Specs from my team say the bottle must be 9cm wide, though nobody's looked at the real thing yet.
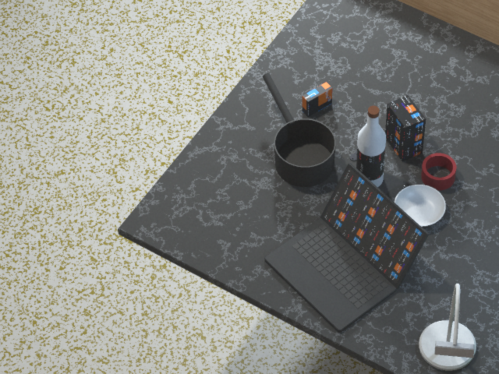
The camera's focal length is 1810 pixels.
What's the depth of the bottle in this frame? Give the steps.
True size ≈ 7.3 cm
Endpoints: (357, 145), (384, 147)
Apparent size = √((384 - 357)² + (147 - 145)²) = 27 px
Depth = focal length × true size / apparent size = 1810 × 7.3 / 27 = 489.4 cm
